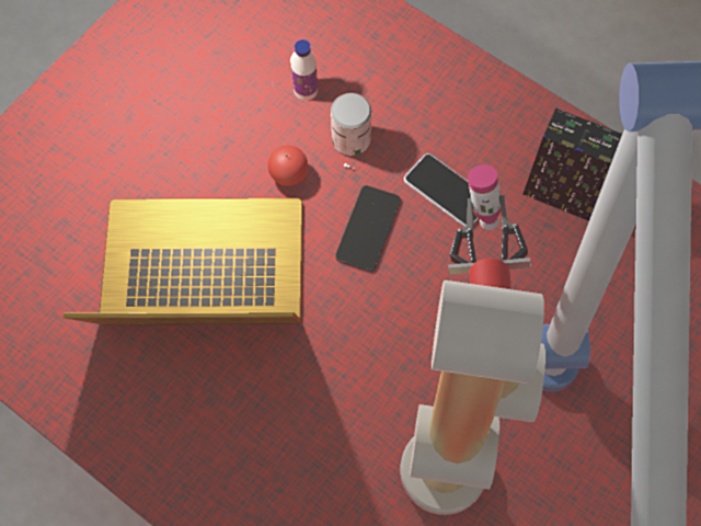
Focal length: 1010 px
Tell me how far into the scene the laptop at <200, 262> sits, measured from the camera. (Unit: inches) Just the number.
71.8
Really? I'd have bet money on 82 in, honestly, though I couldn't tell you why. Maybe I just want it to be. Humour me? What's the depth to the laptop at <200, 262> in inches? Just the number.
71.8
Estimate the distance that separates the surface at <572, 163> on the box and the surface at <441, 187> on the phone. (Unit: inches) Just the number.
10.5
